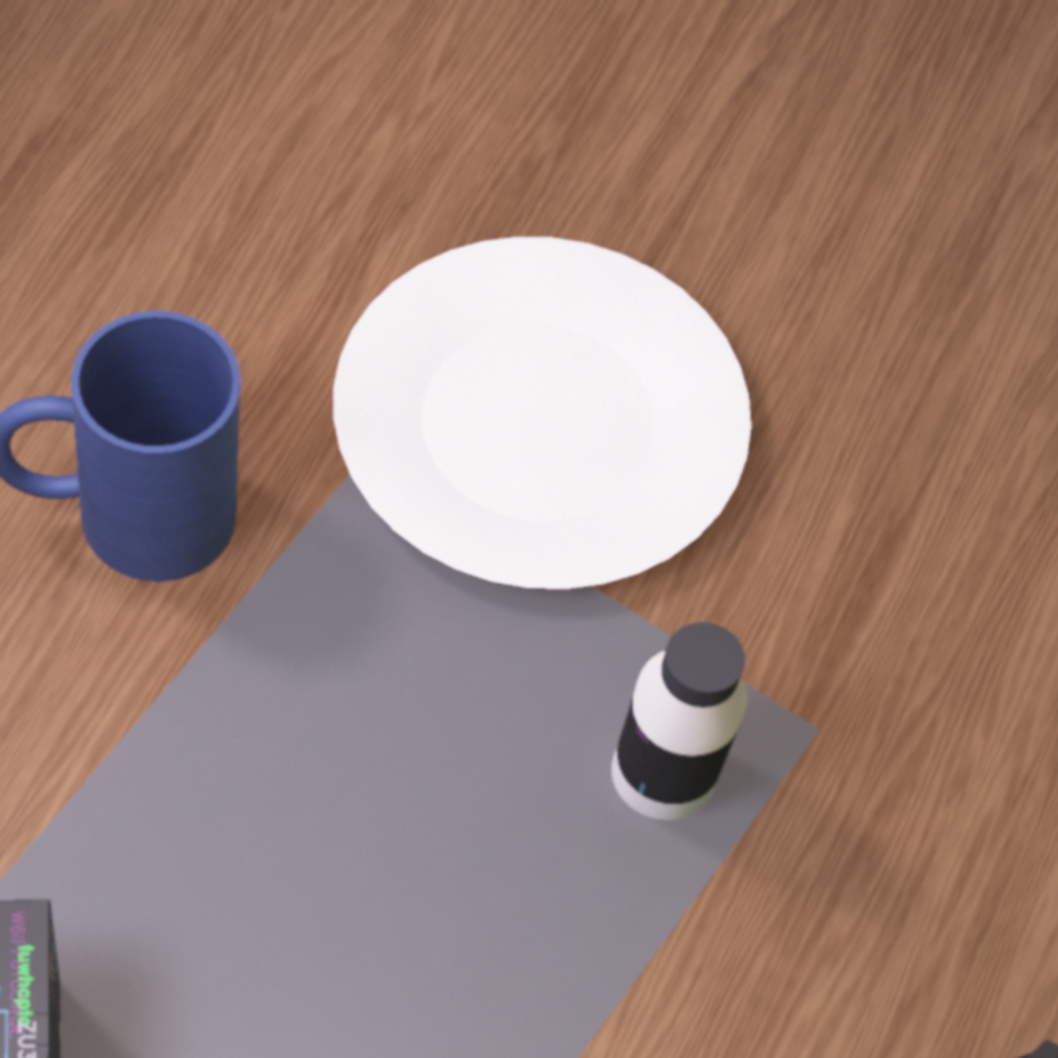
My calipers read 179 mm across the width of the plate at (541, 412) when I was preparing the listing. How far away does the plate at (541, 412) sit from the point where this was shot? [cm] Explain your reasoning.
Actual size ≈ 17.9 cm (as stated)
Edges: (334, 404), (748, 420)
Apparent size = √((748 - 334)² + (420 - 404)²) = 414 px
Focal length ≈ 2720 px
Distance = focal length · actual size / apparent size = 2720 · 17.9 / 414 = 117.6 cm
